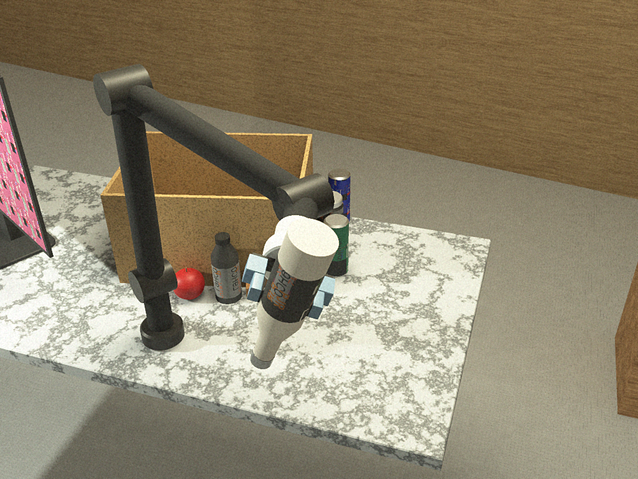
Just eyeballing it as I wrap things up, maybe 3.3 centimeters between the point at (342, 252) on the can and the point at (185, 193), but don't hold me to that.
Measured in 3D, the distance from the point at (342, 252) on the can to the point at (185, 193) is 46.7 centimeters.
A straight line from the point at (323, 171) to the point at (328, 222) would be 249 centimeters long.
